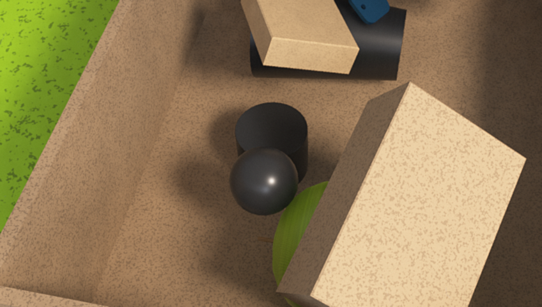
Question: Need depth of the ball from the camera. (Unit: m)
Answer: 0.394

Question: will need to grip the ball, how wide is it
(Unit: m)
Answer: 0.039

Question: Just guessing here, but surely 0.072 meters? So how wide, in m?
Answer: 0.039

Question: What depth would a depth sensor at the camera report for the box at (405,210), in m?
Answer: 0.335

